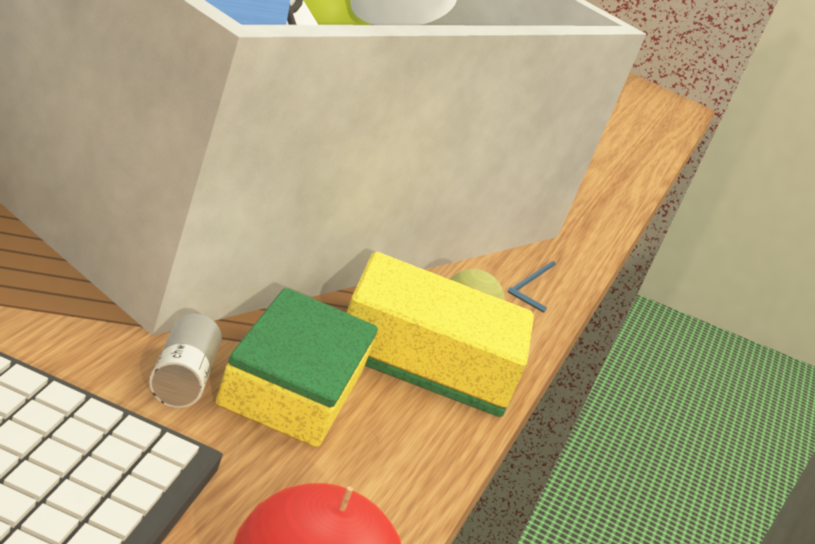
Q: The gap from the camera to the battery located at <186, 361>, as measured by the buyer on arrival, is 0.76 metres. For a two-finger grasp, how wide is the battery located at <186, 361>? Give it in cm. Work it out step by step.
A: Distance ≈ 76.0 cm (as stated)
Endpoints: (162, 351), (210, 370)
Size in the image = sqrt((210 - 162)^2 + (370 - 351)^2) = 52 px
Focal length ≈ 1270 px
True size = distance * size in the image / focal length = 76.0 * 52 / 1270 = 3.1 cm
